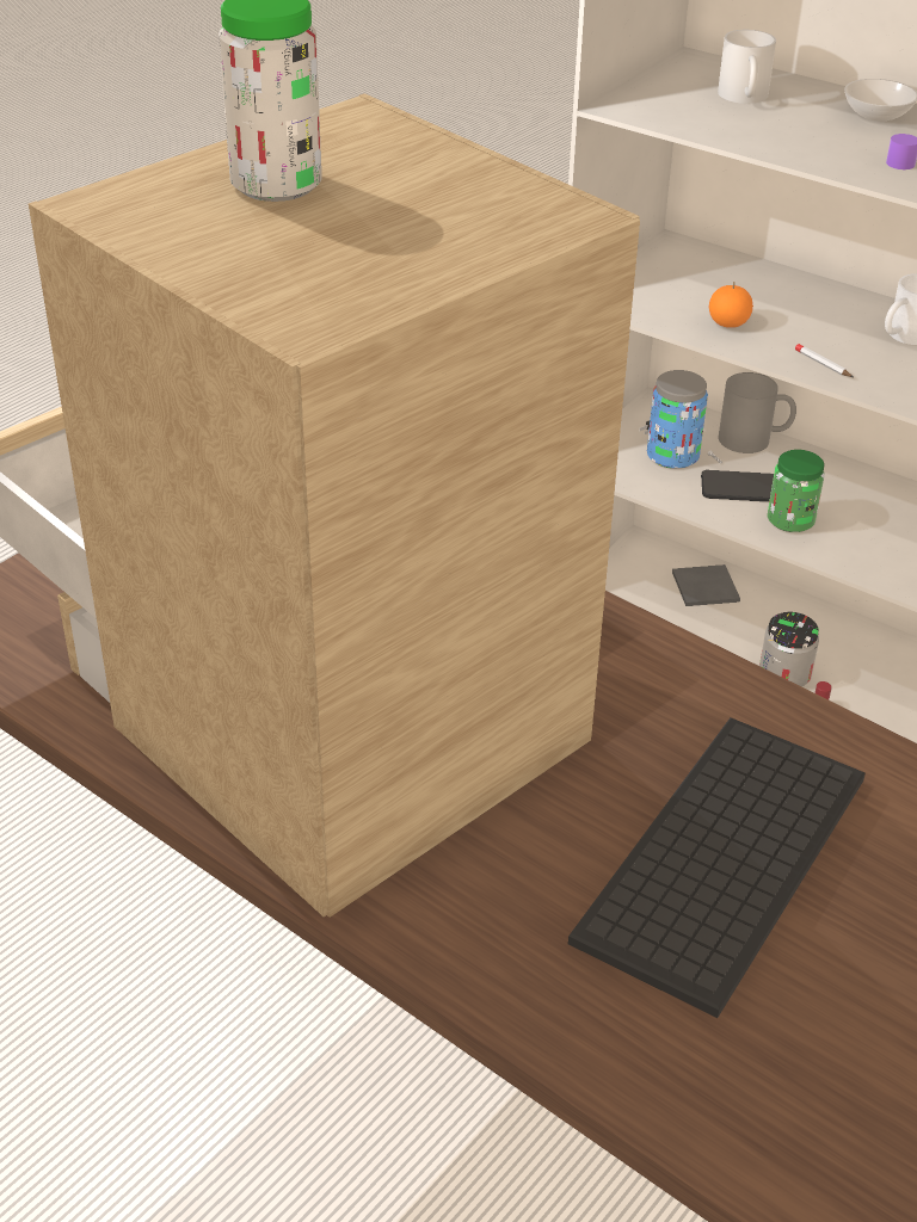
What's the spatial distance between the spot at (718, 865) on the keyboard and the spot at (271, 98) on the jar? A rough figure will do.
27 inches
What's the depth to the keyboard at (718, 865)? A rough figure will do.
52 inches
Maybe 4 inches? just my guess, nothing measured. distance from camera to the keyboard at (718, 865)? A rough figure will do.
52 inches
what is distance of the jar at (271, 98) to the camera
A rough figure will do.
43 inches
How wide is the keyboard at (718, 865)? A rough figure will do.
5 inches
